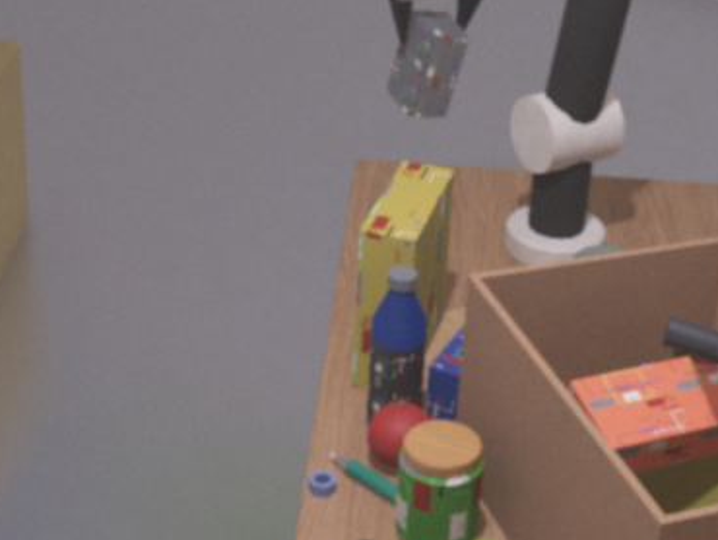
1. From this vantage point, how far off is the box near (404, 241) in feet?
5.8ft.
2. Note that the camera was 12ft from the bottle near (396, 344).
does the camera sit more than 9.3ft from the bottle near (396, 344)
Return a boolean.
True
